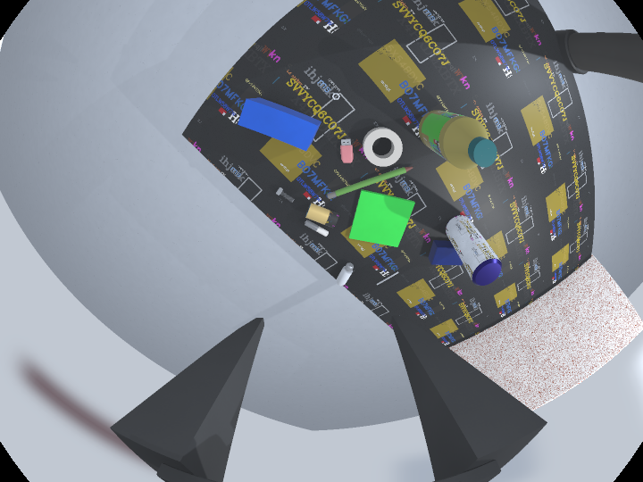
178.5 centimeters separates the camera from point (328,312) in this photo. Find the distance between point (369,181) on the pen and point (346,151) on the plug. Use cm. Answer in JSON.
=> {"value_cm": 6.8}
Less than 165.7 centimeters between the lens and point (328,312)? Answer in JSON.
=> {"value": false}
